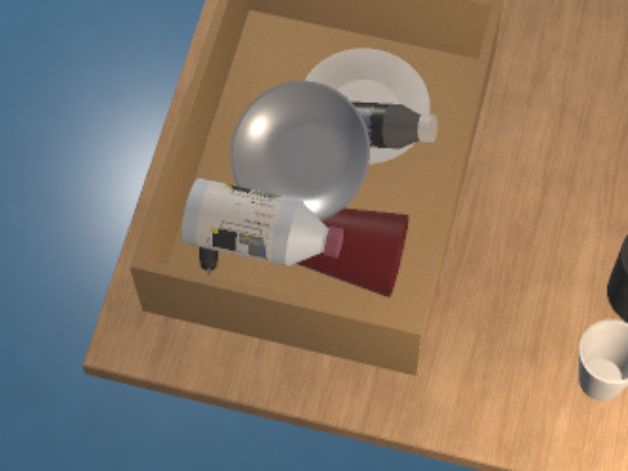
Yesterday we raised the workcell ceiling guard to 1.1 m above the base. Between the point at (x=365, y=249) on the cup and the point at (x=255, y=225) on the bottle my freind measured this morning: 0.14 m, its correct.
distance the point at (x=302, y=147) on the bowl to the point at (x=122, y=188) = 1.28 m
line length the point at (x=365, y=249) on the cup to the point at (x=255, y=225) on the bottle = 0.14 m
